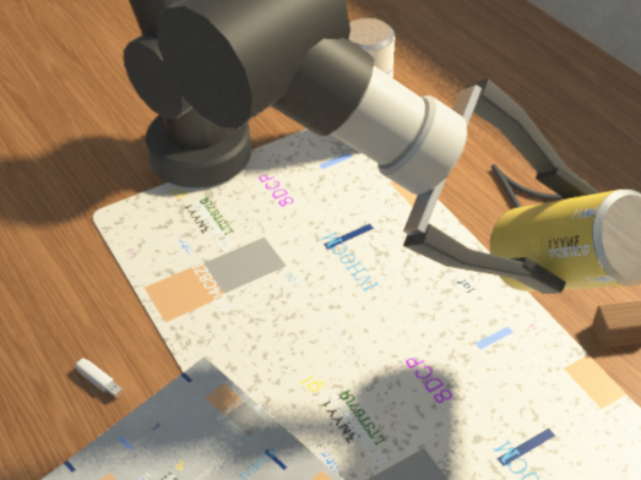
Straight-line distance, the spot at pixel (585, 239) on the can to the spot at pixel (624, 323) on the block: 201 mm.
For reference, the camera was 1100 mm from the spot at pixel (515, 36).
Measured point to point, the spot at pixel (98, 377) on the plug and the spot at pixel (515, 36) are 638 mm apart.
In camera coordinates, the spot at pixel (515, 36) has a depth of 1100 mm.
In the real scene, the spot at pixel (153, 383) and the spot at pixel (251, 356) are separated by 83 mm, point to point.
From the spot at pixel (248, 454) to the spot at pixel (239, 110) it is 249 mm.
